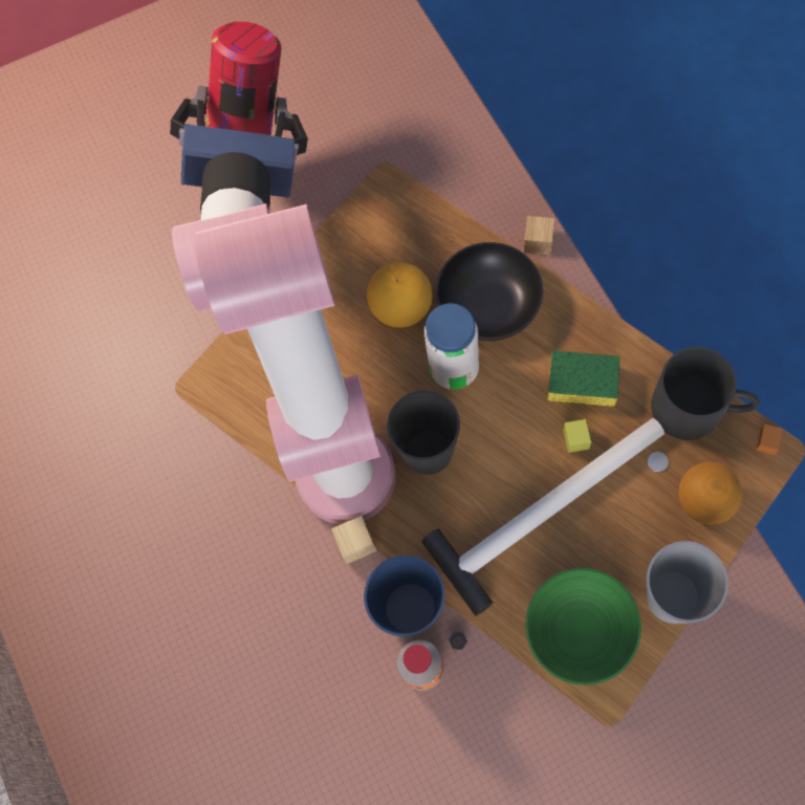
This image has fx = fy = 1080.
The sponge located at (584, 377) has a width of 0.08 m.
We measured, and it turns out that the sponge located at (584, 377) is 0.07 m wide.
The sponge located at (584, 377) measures 0.07 m across.
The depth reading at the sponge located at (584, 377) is 1.11 m.
